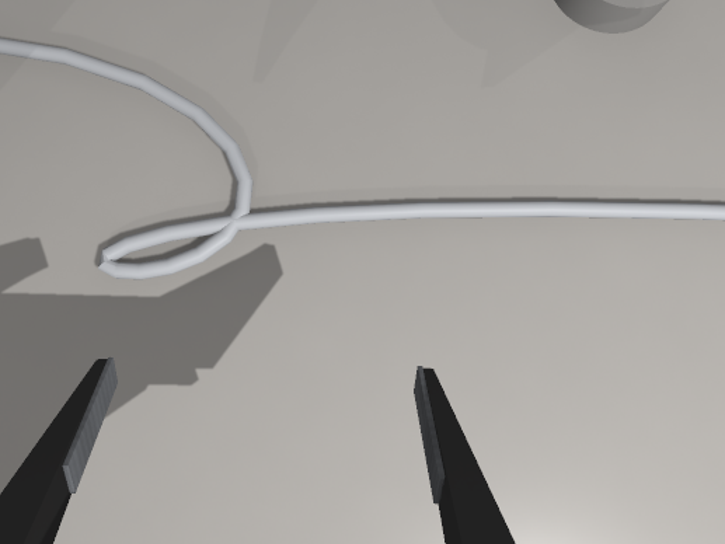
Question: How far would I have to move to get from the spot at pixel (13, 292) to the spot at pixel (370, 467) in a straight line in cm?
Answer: 15.3 cm.

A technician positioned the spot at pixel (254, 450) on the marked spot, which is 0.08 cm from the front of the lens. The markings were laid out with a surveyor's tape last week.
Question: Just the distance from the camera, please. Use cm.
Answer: About 23.2 cm, going by the photo. Is 0.08 cm a typo?

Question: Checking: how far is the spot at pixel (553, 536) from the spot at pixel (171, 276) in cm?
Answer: 17.2 cm.

